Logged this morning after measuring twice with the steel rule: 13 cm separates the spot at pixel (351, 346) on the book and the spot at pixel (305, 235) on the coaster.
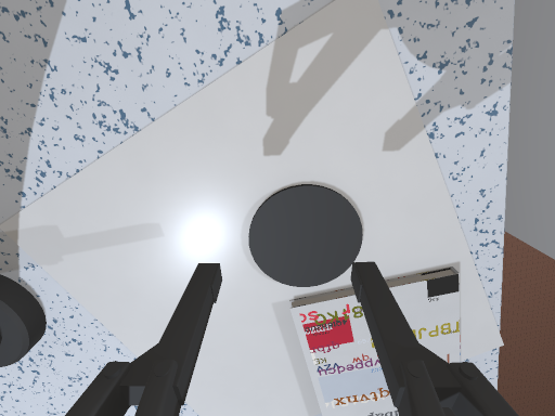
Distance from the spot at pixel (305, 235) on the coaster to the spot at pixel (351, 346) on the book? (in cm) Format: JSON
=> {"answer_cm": 13}
